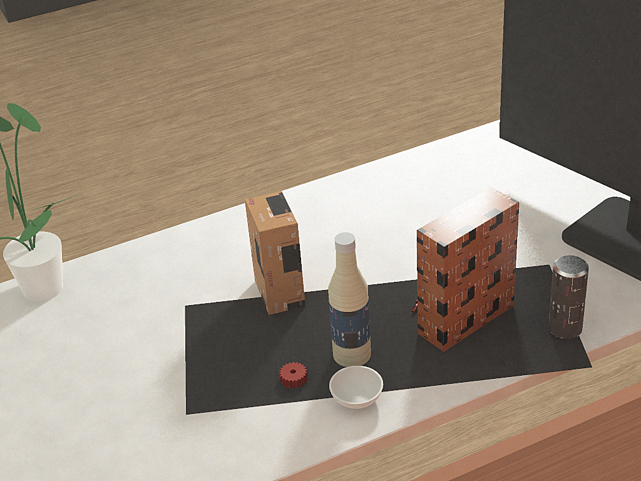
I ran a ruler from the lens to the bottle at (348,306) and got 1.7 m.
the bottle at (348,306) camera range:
1.7 m
